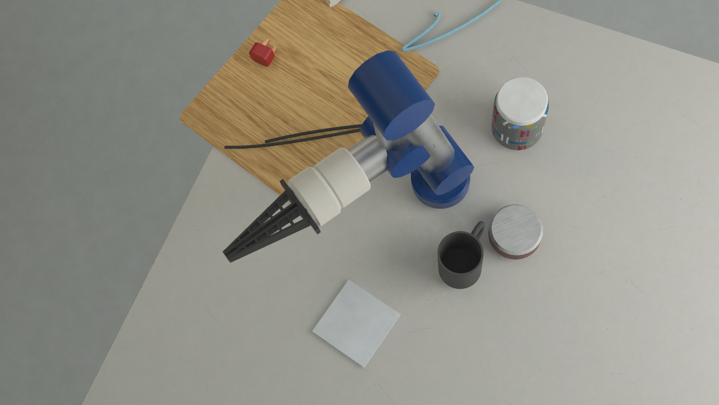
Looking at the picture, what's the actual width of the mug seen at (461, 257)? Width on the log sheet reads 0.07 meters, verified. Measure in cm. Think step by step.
Real span ≈ 7.0 cm (from the question)
So the width is 7.0 cm.
